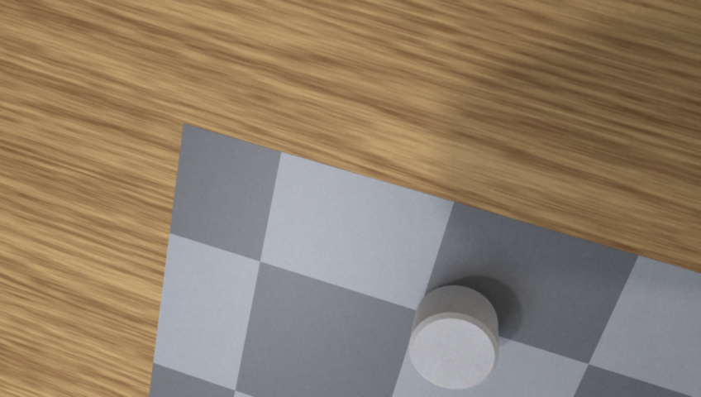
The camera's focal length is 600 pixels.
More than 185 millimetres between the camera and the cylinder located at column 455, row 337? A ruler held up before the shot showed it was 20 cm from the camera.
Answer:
yes
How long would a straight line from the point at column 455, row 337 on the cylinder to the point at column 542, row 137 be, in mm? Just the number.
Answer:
72
